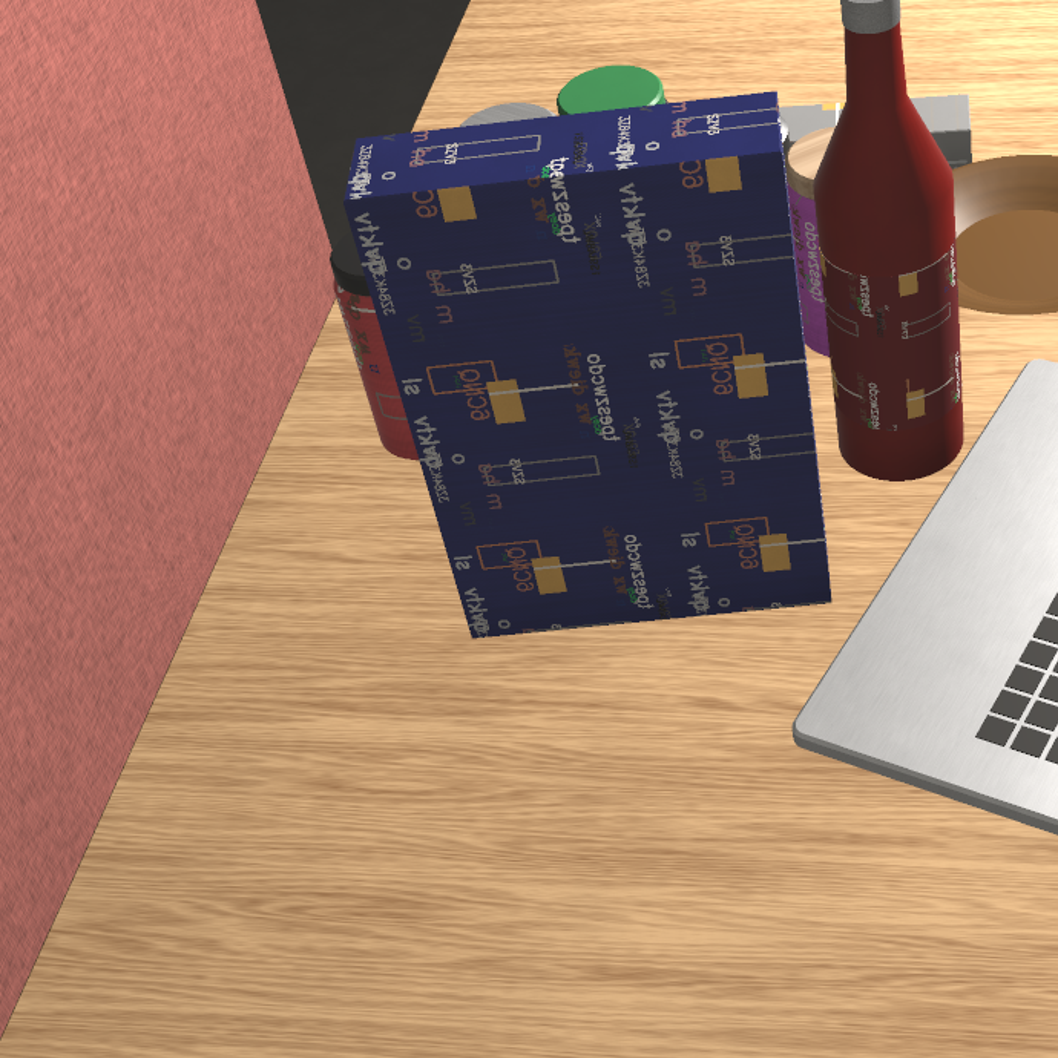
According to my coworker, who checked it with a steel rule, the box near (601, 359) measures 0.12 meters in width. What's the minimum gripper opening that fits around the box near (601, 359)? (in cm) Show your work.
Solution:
Actual size ~ 12.0 cm (as stated)
No estimate is needed, so the answer is 12.0 cm.
